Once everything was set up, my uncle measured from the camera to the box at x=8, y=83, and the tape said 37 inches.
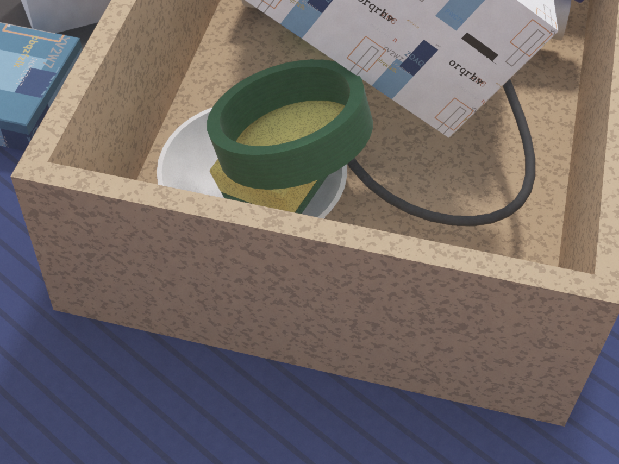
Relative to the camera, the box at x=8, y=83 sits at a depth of 37 inches.
